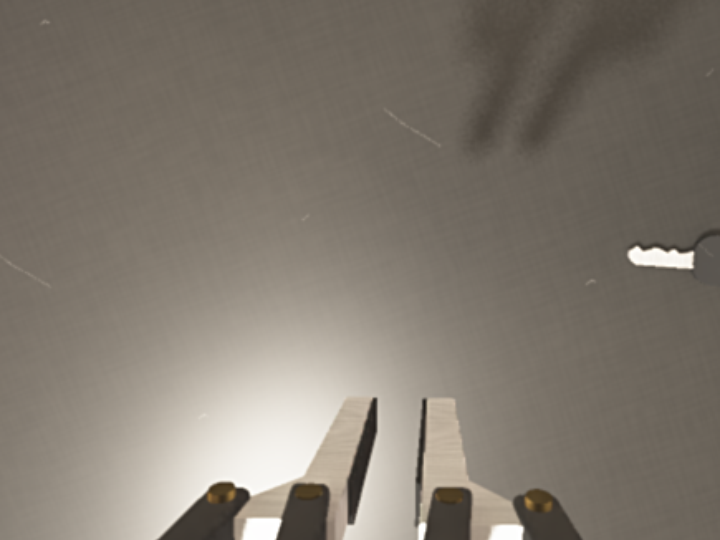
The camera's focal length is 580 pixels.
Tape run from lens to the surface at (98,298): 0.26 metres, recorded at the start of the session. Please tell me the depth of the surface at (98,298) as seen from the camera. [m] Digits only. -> 0.26
